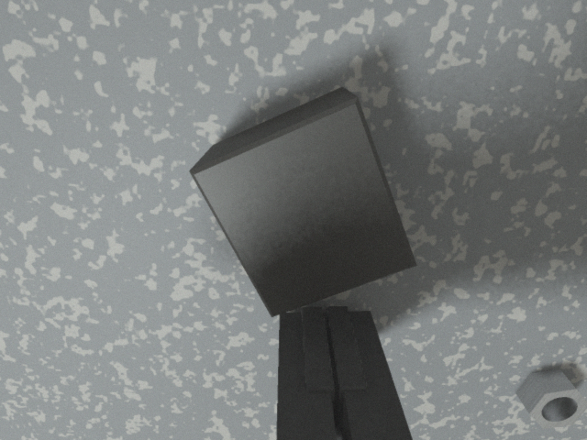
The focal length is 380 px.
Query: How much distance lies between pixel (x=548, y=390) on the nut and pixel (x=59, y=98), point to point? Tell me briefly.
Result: 0.161 metres or so.
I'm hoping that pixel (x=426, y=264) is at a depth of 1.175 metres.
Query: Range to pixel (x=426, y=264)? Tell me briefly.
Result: I'd say 0.108 metres.
